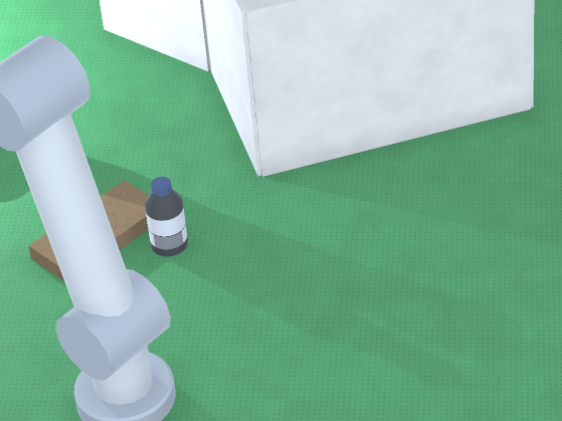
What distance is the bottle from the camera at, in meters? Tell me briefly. Maybe 3.12 m.
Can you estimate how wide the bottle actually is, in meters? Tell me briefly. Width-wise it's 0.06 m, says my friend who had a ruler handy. 0.06 m, as you mentioned.
